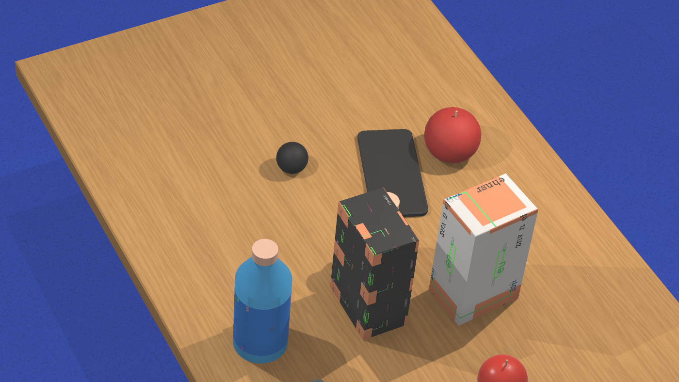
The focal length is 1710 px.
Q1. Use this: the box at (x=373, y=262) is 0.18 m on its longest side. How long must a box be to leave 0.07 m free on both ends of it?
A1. 0.32 m.

